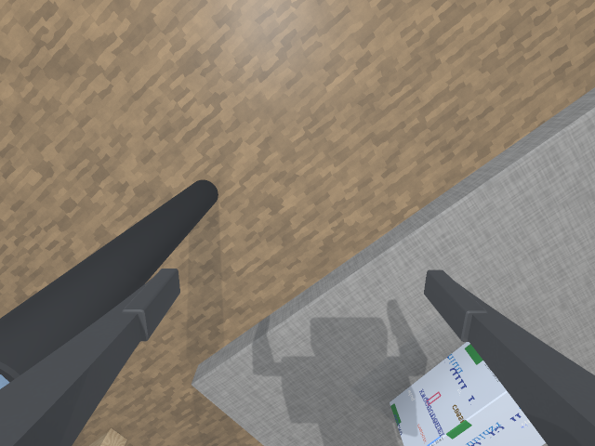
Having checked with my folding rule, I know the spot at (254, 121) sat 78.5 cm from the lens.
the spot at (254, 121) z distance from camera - 78.5 cm
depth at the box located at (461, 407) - 21.8 cm
